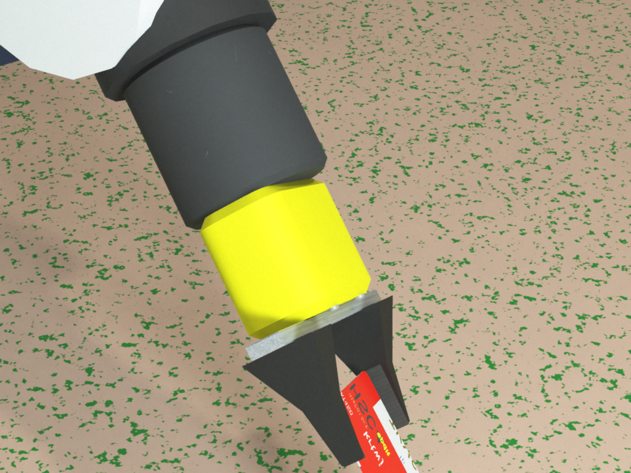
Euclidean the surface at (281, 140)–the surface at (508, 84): 571 millimetres
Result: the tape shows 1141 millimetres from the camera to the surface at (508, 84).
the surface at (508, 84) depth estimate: 1141 millimetres
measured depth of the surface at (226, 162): 594 millimetres
